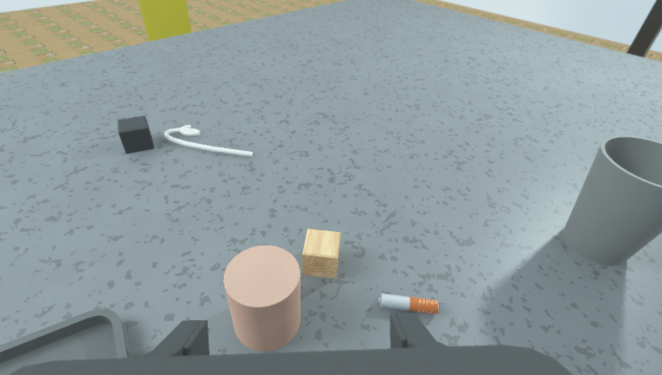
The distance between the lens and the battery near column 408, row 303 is 28 cm.
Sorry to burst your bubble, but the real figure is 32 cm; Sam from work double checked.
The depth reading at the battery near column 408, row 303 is 32 cm.
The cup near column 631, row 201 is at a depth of 32 cm.
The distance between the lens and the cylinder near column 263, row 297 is 26 cm.
